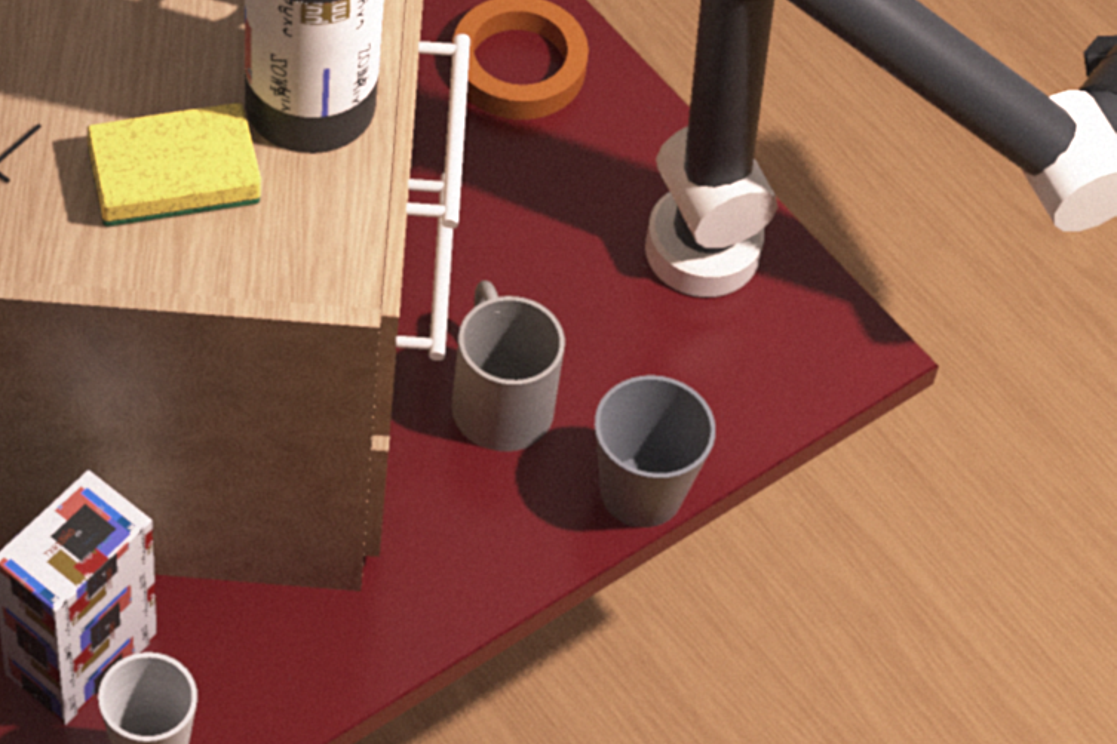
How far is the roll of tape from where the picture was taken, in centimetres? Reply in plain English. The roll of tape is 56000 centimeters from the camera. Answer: About 260 centimeters, going by the photo. Is 56000 centimeters a typo?
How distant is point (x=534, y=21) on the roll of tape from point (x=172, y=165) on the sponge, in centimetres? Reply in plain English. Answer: About 61 centimeters apart.
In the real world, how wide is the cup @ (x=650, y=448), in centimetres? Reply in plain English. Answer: roughly 8 centimeters
